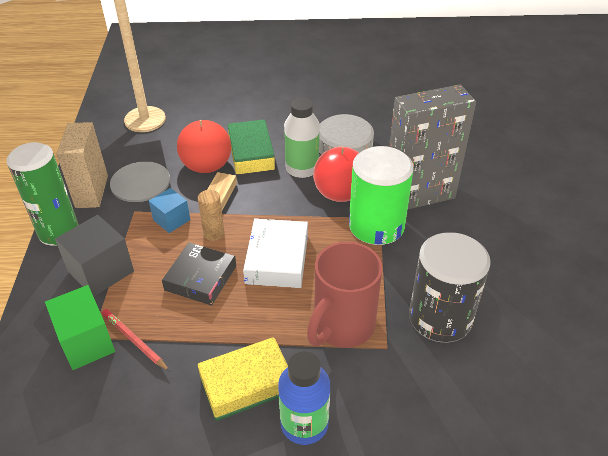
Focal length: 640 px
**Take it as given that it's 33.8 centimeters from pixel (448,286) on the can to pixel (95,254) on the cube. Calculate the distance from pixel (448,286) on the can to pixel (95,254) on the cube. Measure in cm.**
33.8 centimeters.

